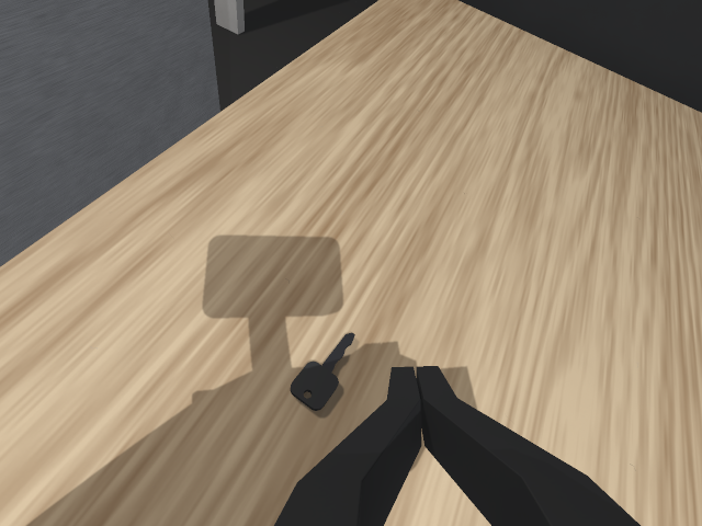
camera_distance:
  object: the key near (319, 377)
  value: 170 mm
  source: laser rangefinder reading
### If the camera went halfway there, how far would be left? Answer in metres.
It works out to 0.085 m.

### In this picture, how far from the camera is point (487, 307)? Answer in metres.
That's 0.209 m.

